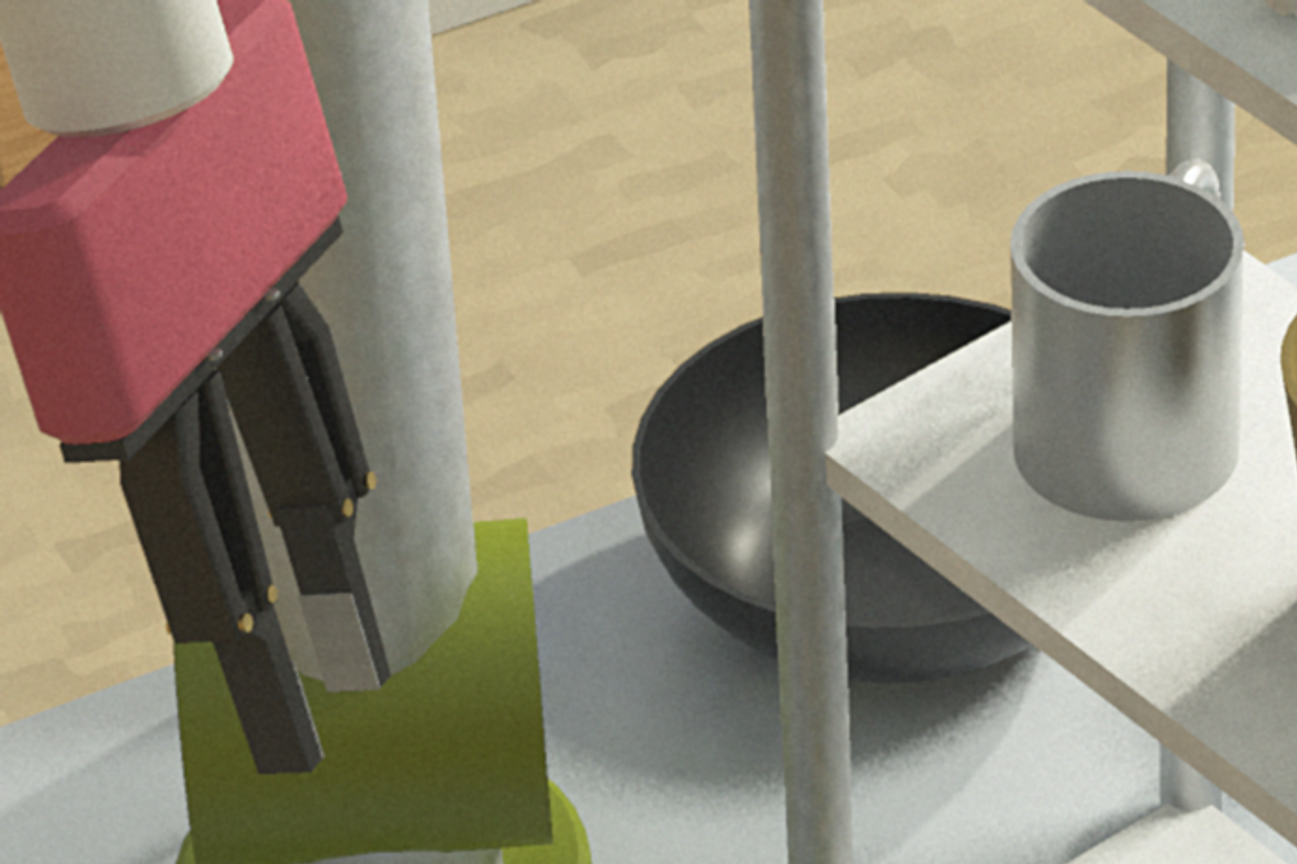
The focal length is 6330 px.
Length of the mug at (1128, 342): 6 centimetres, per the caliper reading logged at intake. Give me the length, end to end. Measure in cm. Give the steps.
True size = 6.0 cm (given)
No estimate is needed, so the answer is 6.0 cm.
